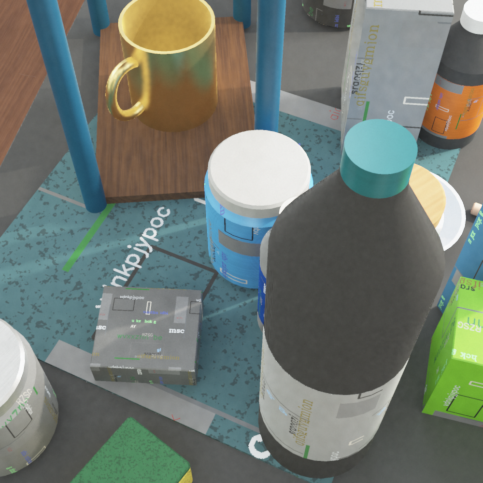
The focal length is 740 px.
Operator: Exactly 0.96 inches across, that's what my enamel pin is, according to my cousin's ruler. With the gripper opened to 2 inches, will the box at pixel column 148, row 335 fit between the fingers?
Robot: nope
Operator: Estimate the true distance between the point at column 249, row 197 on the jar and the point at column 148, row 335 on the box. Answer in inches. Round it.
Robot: around 5 inches
